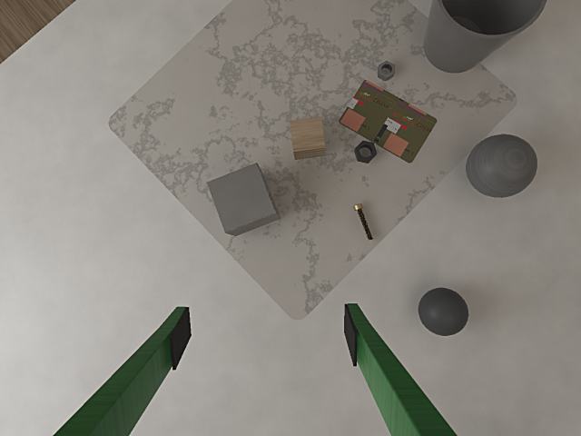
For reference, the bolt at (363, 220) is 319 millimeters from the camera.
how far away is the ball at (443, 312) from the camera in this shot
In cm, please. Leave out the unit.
27.9
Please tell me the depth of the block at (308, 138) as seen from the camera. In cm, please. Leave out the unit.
30.9
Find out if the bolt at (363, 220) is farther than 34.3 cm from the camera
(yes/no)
no
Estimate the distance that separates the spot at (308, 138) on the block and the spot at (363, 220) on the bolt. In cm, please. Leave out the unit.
8.1
